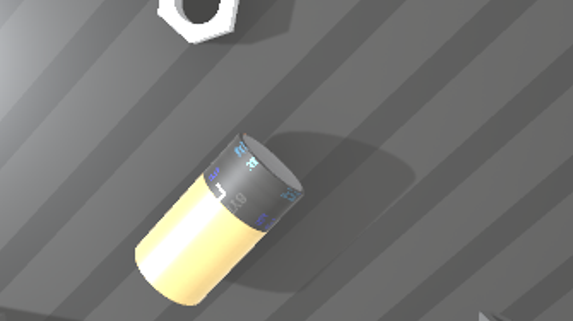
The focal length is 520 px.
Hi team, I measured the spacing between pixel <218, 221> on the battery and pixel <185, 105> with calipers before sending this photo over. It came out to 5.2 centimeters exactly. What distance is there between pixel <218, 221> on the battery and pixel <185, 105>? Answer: 5.2 centimeters
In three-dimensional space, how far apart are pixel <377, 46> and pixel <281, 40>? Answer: 3.6 centimeters
